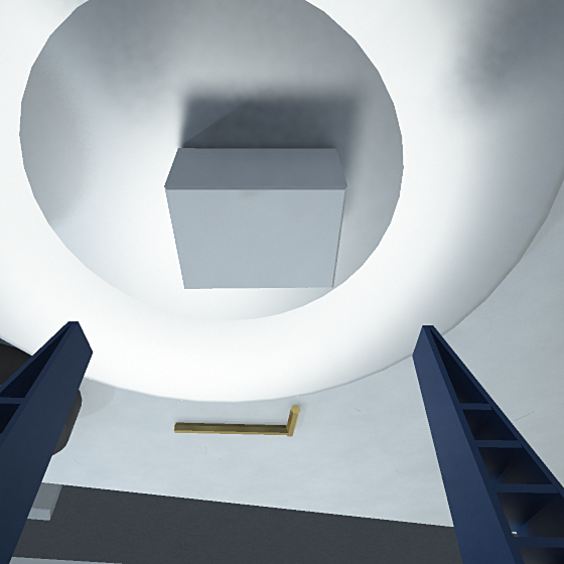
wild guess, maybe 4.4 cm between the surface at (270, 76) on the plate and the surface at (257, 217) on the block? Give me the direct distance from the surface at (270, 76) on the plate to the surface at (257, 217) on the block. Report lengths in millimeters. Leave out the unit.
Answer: 48
